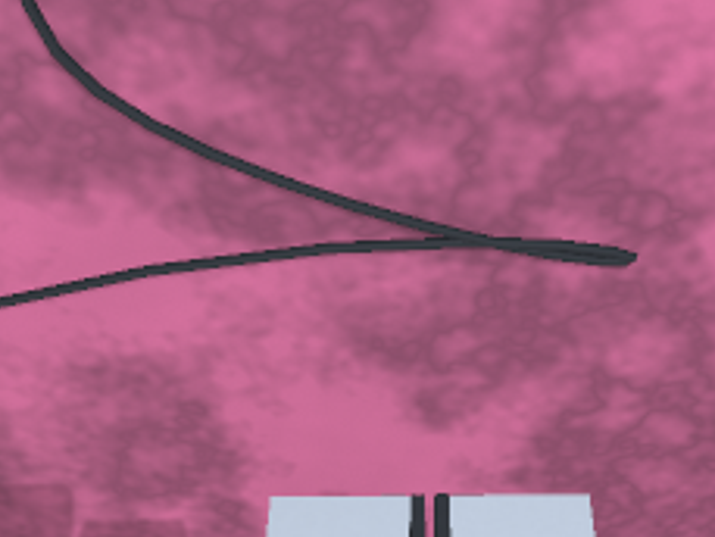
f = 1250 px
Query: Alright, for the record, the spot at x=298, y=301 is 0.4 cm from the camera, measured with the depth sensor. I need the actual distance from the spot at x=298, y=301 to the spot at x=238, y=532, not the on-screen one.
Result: ~0.124 m
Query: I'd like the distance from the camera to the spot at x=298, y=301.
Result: That 0.4 cm doesn't fit this picture. I'd estimate 0.4 m.
